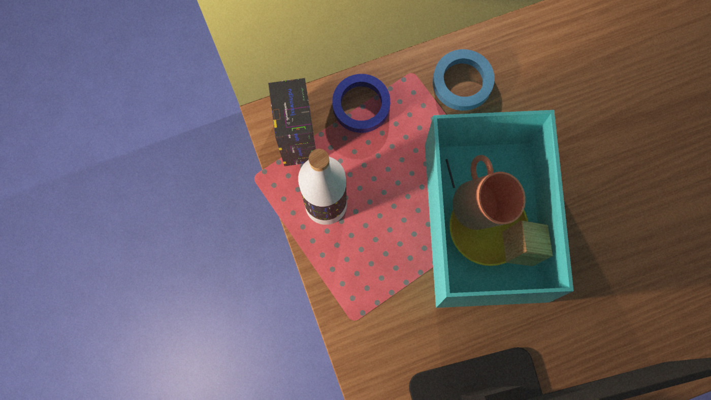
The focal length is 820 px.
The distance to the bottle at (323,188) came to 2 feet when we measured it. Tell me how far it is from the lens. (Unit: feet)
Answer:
2
